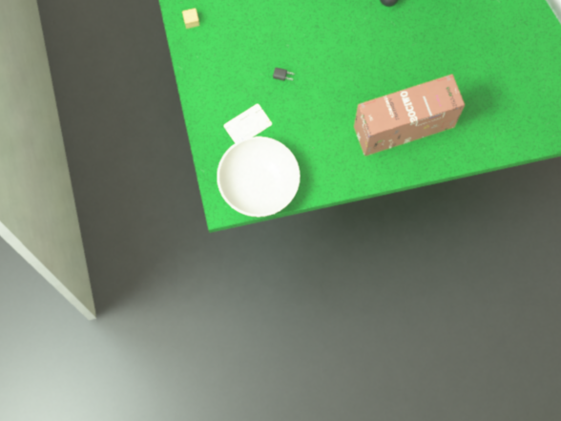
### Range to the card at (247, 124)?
Measured from the camera, the card at (247, 124) is 2.44 meters away.

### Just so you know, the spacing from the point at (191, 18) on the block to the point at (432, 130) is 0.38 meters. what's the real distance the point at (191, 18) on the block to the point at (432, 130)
The segment joining the point at (191, 18) on the block and the point at (432, 130) has a length of 0.38 meters.

